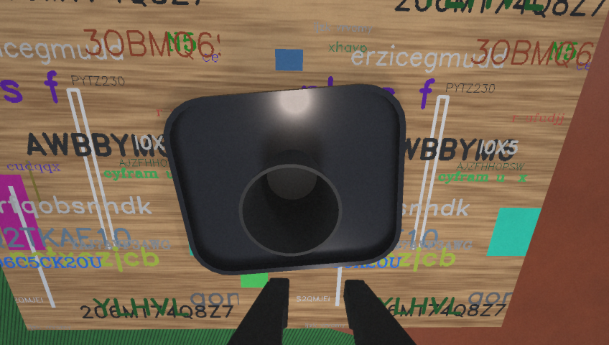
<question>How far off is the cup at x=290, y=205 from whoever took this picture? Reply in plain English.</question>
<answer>I'd say 328 millimeters.</answer>
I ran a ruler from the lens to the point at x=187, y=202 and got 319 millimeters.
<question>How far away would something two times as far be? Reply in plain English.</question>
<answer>That would be 638 millimeters.</answer>
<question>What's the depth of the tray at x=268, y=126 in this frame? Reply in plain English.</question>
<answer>The depth is 295 millimeters.</answer>
